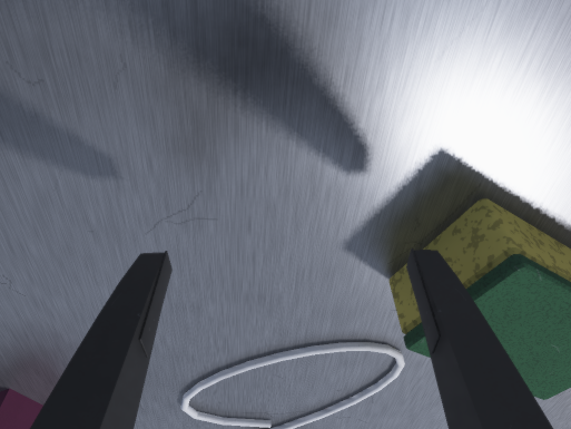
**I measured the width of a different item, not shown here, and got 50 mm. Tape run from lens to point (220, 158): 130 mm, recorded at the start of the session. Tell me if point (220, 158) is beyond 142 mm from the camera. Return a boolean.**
false

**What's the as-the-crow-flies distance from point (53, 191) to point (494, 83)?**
Straight line: 137 mm.

